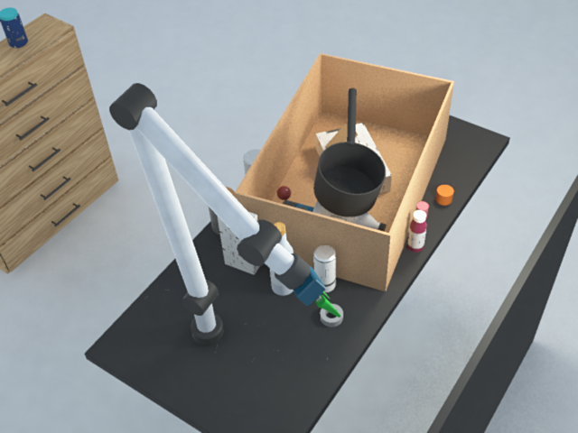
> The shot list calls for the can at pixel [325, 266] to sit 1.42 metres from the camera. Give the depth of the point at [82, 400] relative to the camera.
~2.82 metres
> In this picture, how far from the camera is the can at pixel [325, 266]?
~1.87 metres
